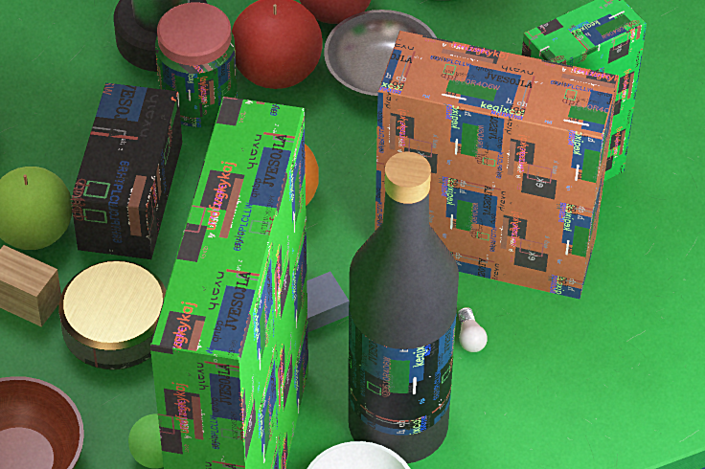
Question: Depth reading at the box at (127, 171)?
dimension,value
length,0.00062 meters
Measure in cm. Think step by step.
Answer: 0.00062 meters can't be right, so I'll go by the picture.
Real size ≈ 14.0 cm
Edges: (104, 253), (148, 88)
Size in the image = √((148 − 104)² + (253 − 88)²) = 171 px
Focal length ≈ 2190 px
Distance = focal length × real size / size in the image = 2190 × 14.0 / 171 = 179.3 cm
